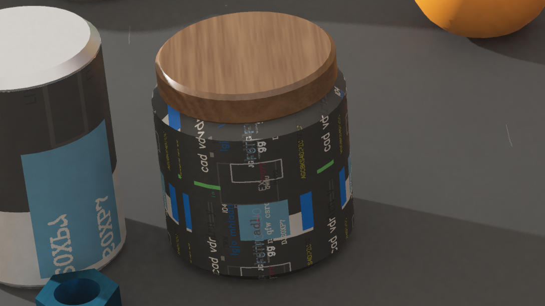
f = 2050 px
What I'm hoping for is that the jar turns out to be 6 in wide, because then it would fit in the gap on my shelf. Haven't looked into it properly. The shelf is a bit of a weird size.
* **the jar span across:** 3.4 in
